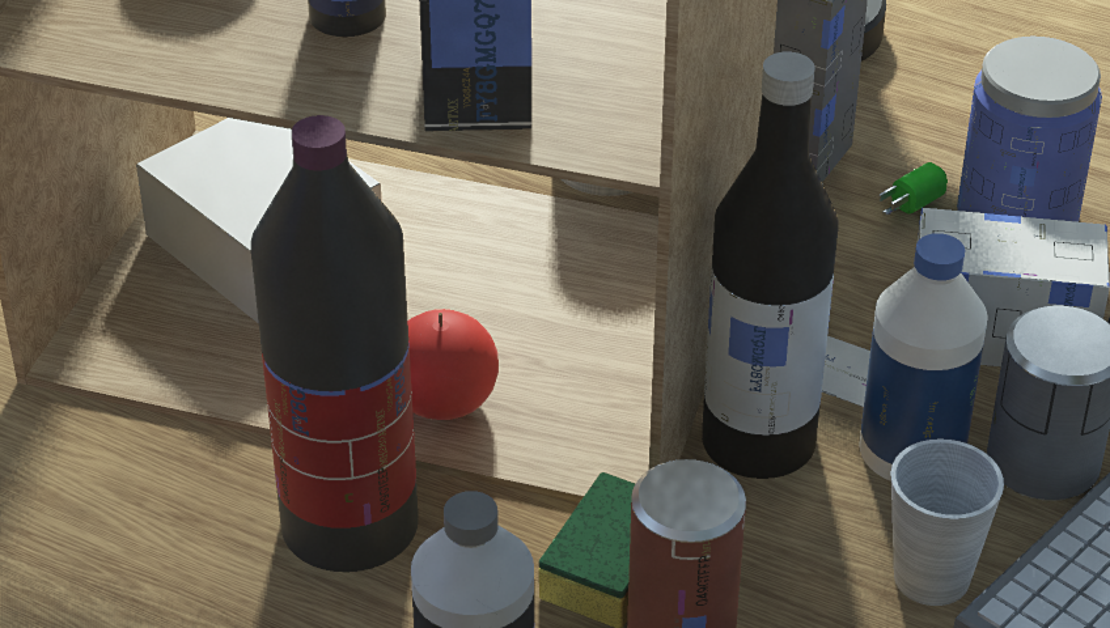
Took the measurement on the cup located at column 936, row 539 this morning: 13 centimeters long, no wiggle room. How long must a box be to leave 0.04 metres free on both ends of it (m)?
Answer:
0.21 metres.
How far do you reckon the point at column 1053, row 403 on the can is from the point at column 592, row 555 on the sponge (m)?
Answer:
0.39 metres.
